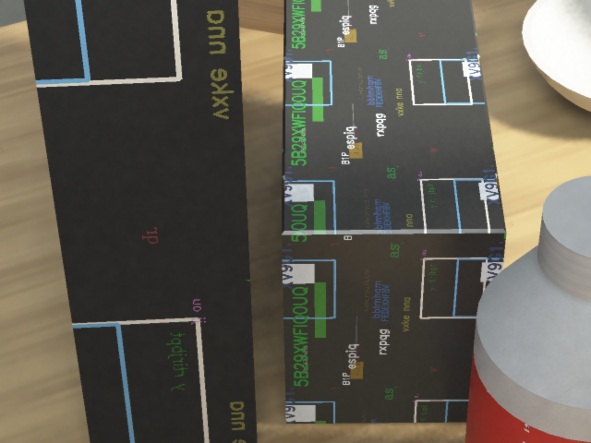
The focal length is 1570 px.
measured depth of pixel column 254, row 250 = 20.6 inches
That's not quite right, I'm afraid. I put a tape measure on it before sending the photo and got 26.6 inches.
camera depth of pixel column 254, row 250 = 26.6 inches
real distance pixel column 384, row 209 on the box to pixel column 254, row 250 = 5.6 inches
